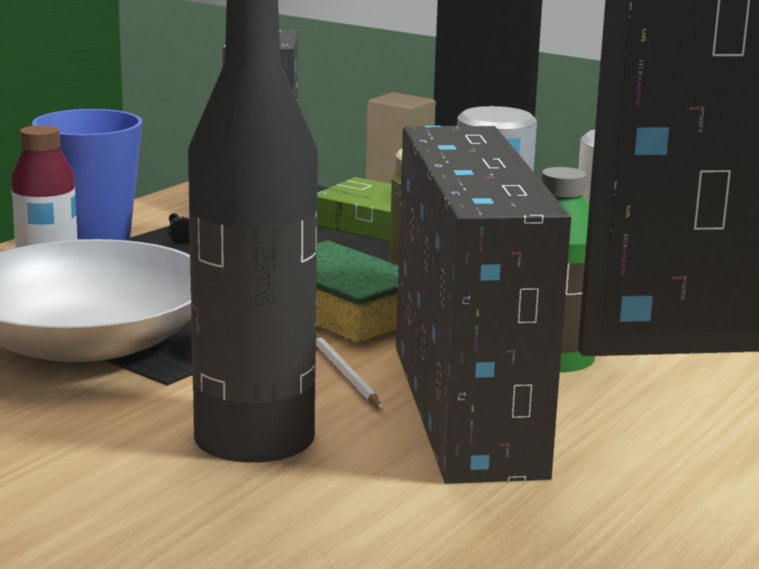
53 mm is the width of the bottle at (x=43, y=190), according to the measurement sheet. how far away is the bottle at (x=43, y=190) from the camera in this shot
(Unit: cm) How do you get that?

Physical span = 5.3 cm (as stated)
Opposite edges: (12, 187), (73, 183)
Span in the image = sqrt((73 - 12)**2 + (187 - 183)**2) = 61 px
Focal length ~ 1450 px
Depth = focal length * physical span / span in the image = 1450 * 5.3 / 61 = 126.0 cm
